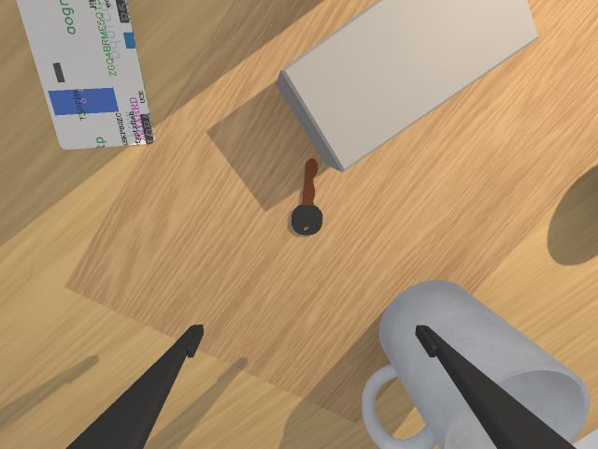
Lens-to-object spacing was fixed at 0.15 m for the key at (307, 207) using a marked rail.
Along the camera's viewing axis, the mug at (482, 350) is 0.122 m out.
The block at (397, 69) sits 0.106 m from the camera.
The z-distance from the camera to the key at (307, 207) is 0.15 m.
